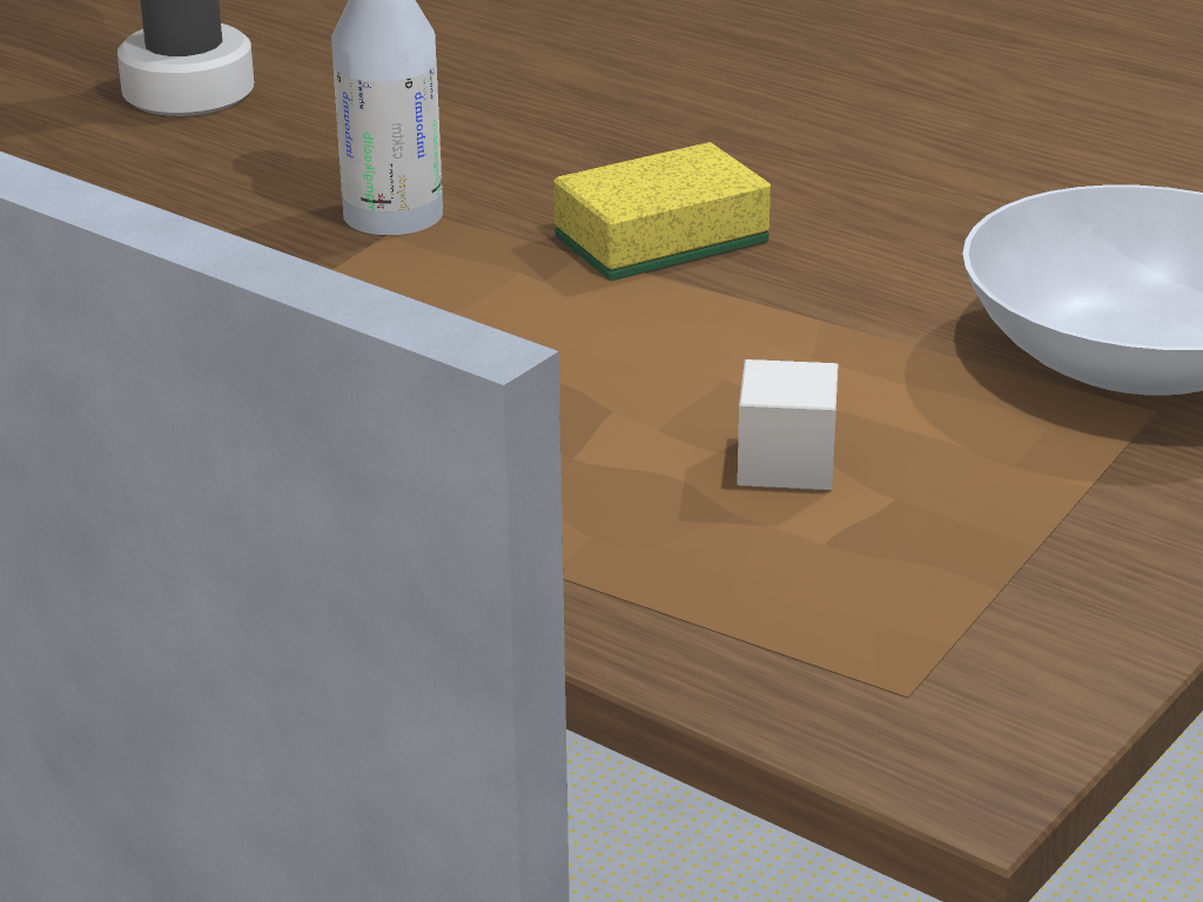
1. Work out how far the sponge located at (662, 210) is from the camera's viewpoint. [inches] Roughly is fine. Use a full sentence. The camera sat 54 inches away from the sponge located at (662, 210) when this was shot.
The z-distance from the camera to the sponge located at (662, 210) is 54 inches.
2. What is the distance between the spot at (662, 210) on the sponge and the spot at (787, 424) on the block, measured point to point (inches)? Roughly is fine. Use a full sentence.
In the real scene, the spot at (662, 210) on the sponge and the spot at (787, 424) on the block are separated by 10 inches, point to point.
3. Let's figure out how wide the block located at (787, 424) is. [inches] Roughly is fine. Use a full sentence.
The span of the block located at (787, 424) from edge to edge is 2 inches.
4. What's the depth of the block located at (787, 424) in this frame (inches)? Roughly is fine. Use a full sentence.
The camera is separated from the block located at (787, 424) by 46 inches.
